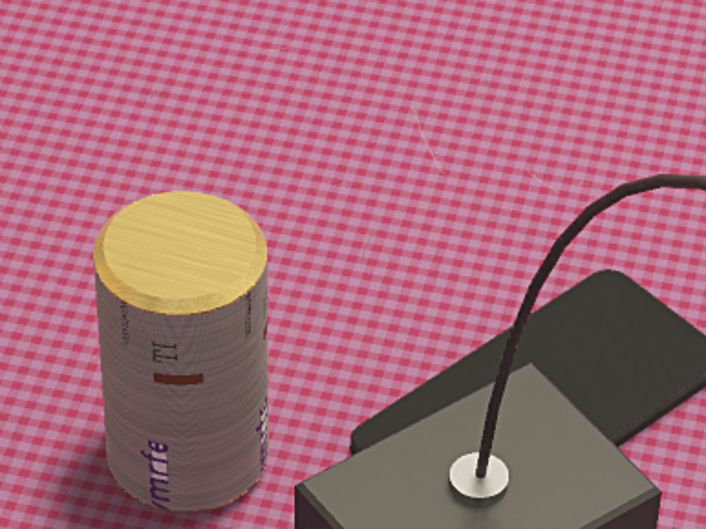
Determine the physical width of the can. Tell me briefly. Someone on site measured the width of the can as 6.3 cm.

You said it's 6.3 cm.

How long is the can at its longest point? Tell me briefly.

It's 12.9 cm long.

